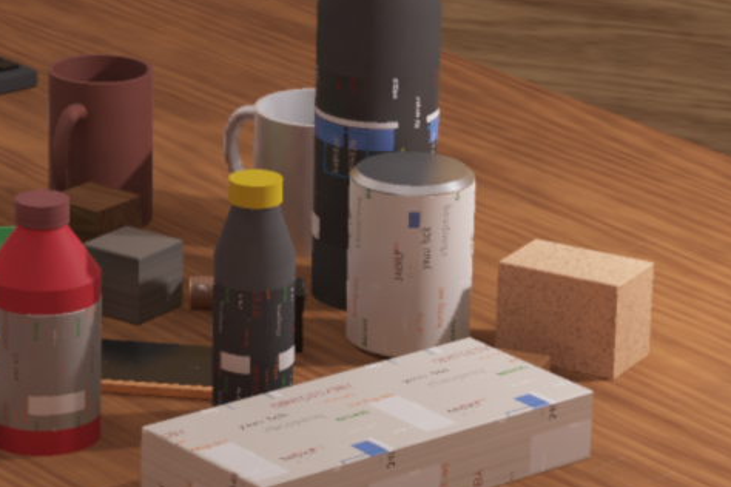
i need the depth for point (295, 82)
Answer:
2.78 m
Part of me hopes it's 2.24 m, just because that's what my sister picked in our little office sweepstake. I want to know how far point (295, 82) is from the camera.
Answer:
2.78 m
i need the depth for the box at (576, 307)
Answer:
2.22 m
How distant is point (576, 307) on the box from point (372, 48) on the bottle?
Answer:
0.2 m
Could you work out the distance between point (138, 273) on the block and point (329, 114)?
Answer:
0.15 m
